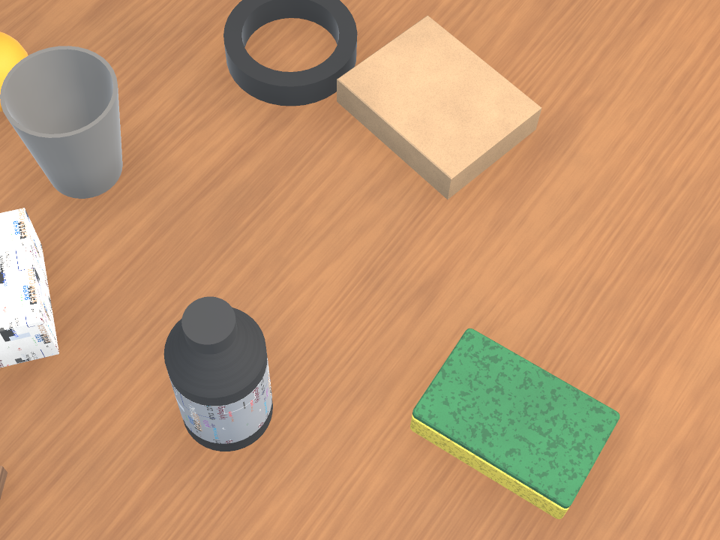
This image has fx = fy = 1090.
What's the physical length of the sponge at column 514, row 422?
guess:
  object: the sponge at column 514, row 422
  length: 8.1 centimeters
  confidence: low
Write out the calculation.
Depth ≈ 68.8 cm
Edge pixels: (434, 377), (591, 467)
Size in the image = √((591 − 434)² + (467 − 377)²) = 181 px
Physical size = depth × size in the image ÷ focal length = 68.8 × 181 ÷ 1090 = 11.4 cm
